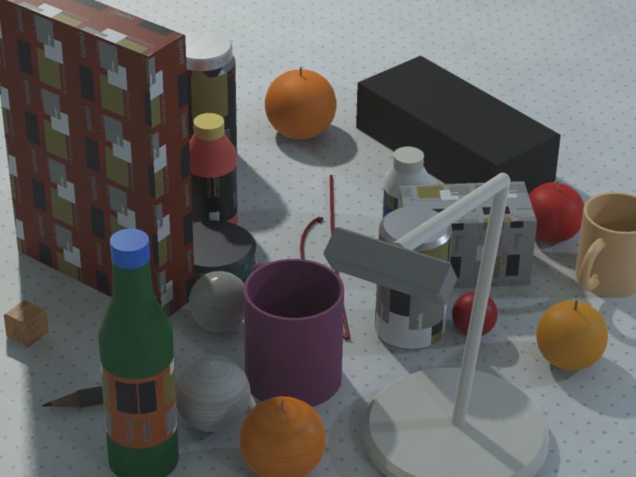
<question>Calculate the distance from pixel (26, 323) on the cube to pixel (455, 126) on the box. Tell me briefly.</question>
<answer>0.51 metres or so.</answer>
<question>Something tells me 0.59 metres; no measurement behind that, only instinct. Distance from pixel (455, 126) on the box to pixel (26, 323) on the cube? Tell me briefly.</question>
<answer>Approximately 0.51 metres.</answer>
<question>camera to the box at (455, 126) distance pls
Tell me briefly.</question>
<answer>1.76 metres from the camera.</answer>
